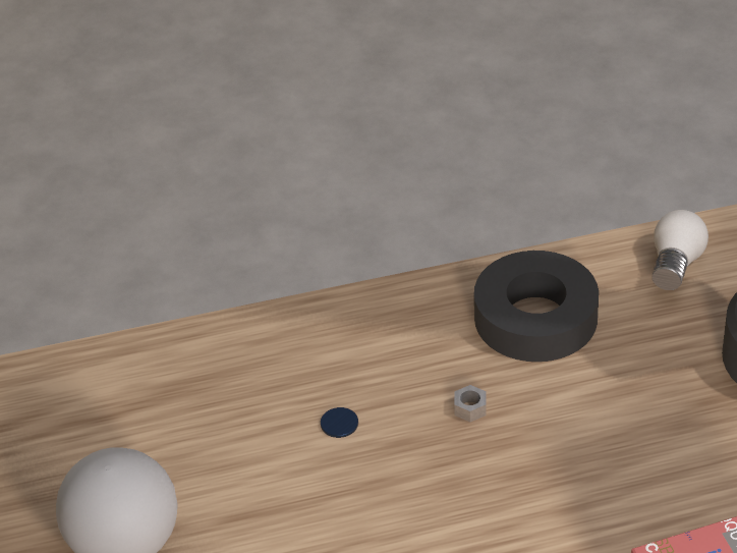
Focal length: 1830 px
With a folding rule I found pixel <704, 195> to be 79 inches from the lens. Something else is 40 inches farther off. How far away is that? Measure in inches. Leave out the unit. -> 119
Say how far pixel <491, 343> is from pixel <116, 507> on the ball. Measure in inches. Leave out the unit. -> 9.1
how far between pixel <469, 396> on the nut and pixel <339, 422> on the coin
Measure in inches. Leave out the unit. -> 2.7
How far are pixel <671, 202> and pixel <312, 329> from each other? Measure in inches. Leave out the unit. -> 42.6
